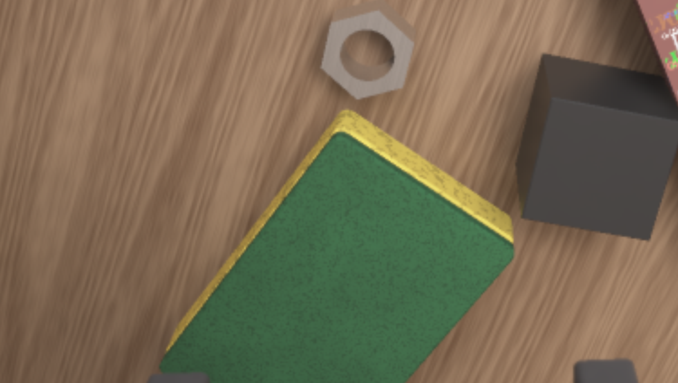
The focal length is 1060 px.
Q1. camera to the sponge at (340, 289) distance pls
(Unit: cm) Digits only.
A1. 34.6

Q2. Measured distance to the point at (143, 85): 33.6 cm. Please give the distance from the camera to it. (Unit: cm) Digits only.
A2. 33.6

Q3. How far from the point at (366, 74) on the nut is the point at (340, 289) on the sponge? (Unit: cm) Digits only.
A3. 6.7

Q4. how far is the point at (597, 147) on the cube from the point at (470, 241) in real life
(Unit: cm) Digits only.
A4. 5.3

